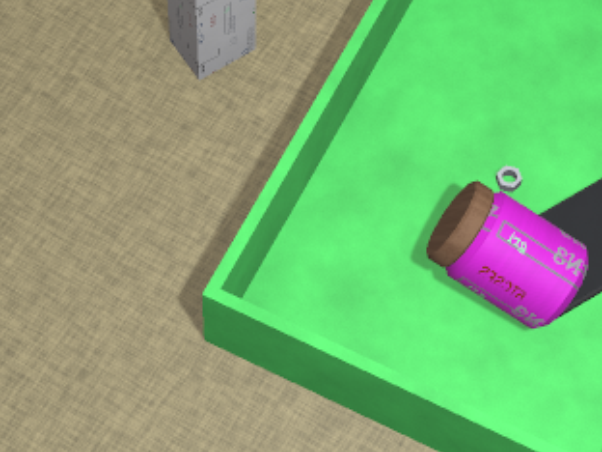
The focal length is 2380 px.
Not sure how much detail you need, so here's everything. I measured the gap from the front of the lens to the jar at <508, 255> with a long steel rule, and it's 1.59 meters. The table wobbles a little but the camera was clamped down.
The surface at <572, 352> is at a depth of 1.65 meters.
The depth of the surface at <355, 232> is 1.69 meters.
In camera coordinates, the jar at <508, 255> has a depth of 1.59 meters.
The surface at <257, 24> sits 1.77 meters from the camera.
